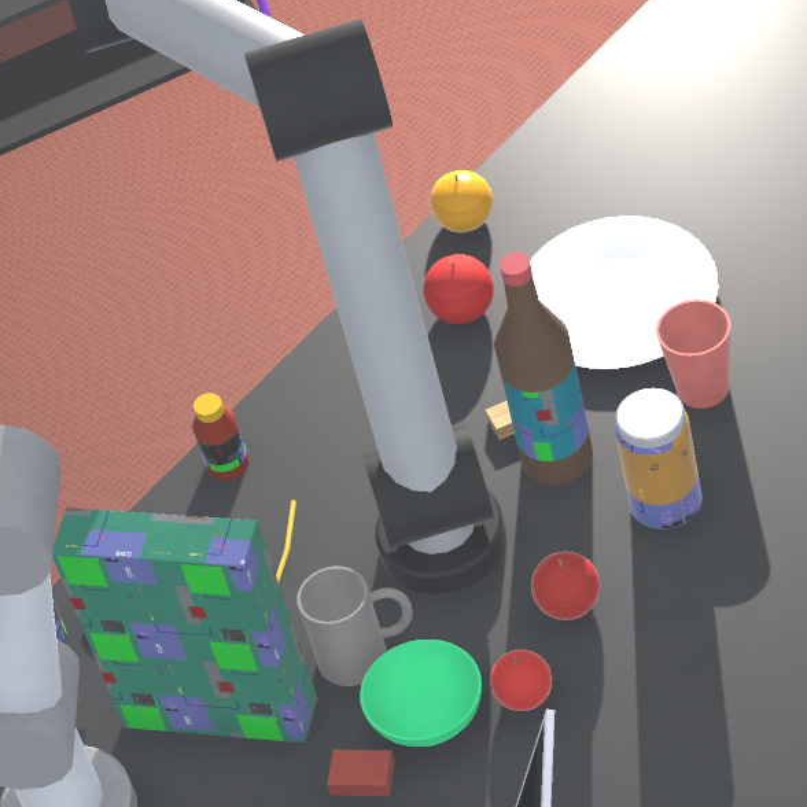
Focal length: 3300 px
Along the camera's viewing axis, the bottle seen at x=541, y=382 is 3.31 m out.
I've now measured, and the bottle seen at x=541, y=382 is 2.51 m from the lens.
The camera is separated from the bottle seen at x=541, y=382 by 2.51 m.
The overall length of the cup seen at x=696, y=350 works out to 0.09 m.
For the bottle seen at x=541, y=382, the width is 0.06 m.
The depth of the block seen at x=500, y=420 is 2.64 m.
